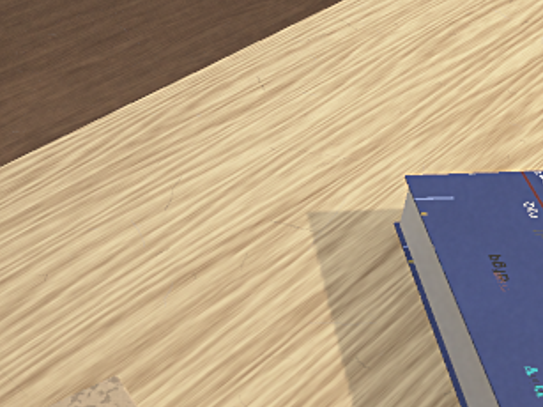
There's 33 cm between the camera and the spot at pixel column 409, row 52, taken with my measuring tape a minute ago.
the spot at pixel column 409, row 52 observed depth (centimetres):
33
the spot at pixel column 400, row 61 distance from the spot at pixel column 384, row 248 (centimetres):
12
